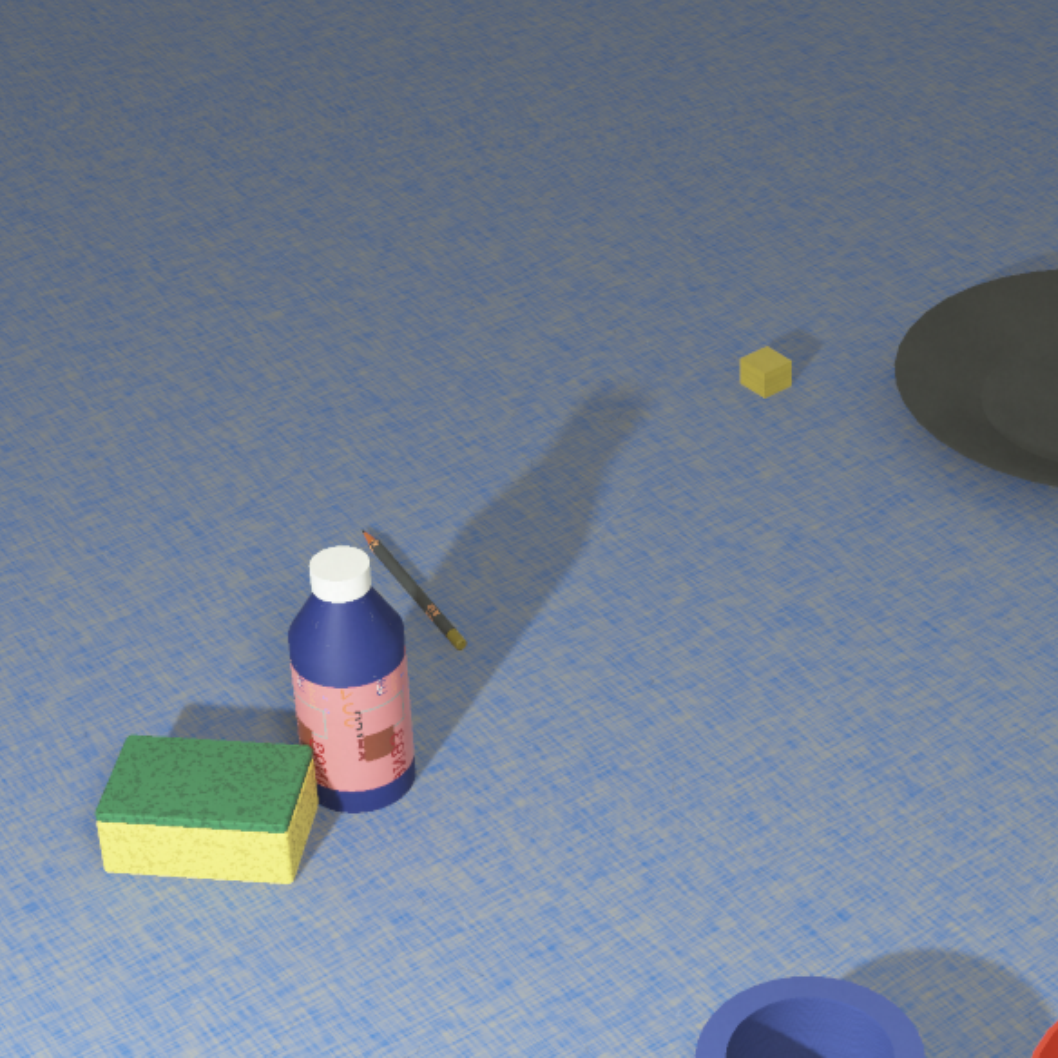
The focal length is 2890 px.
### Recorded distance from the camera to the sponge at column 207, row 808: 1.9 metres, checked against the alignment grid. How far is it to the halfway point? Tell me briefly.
That comes to 0.95 metres.

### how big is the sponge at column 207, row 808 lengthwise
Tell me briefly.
The longest visible dimension of the sponge at column 207, row 808 is 0.14 metres.

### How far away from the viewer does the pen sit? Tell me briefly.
The z-distance from the camera to the pen is 2.17 metres.

